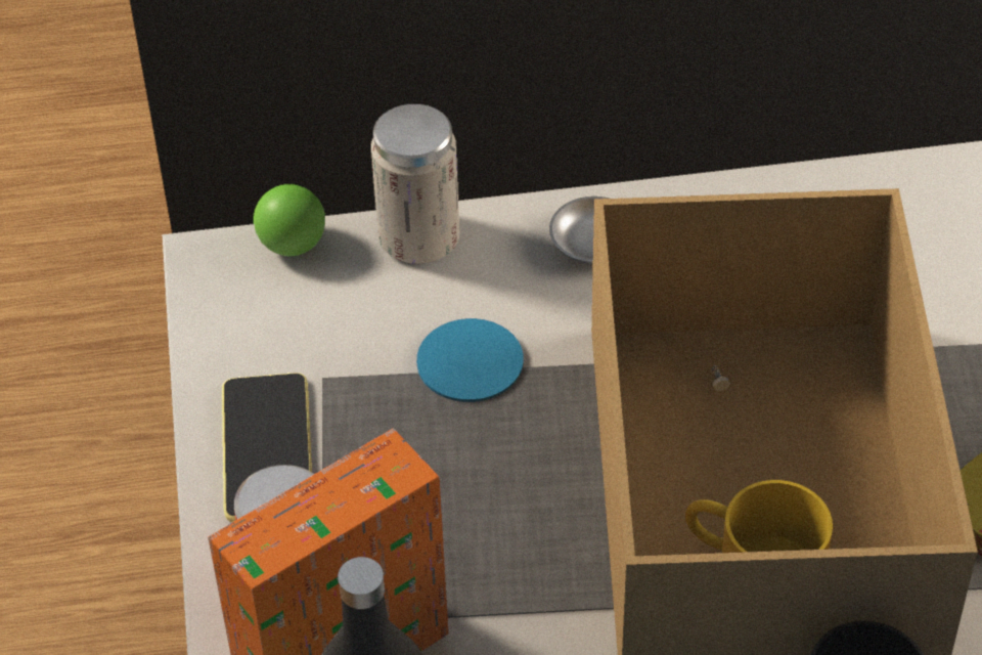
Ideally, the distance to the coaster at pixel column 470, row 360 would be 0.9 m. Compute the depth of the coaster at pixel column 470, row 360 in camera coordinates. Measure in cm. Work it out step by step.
Physical size ≈ 9.5 cm
Edge pixels: (416, 360), (523, 360)
Size in pixels = 523 − 416 = 107 px
Focal length ≈ 2210 px
Distance = focal length × physical size ÷ size in pixels = 2210 × 9.5 ÷ 107 = 196.2 cm
